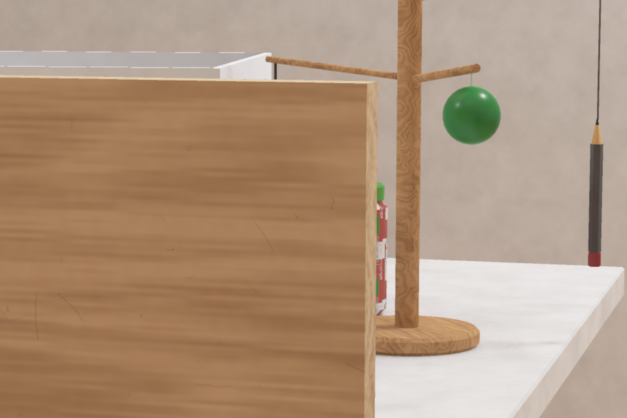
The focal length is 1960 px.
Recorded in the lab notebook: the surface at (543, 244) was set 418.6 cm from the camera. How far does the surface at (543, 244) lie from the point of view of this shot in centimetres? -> 418.6 cm
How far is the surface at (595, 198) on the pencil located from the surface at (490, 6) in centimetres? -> 257.5 cm
